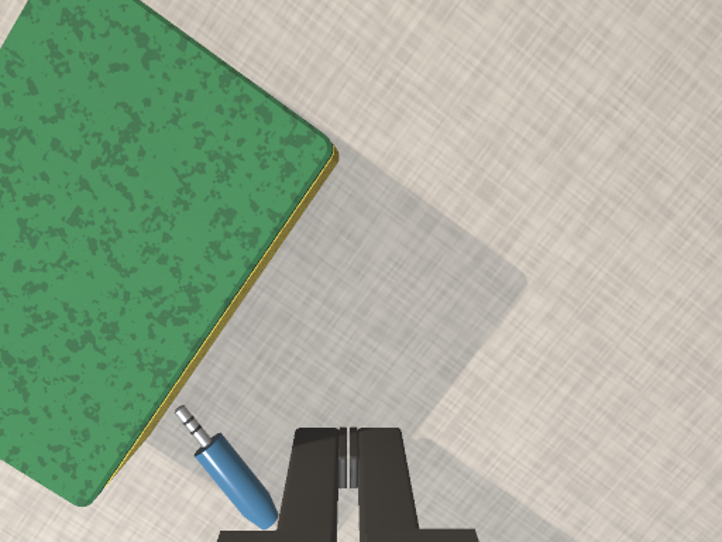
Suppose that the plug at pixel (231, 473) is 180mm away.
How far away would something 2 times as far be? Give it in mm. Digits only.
360

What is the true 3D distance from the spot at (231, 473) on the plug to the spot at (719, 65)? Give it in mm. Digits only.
206

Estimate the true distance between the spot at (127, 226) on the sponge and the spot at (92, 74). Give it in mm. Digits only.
37

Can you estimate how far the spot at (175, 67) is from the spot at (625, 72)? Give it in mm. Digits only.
136

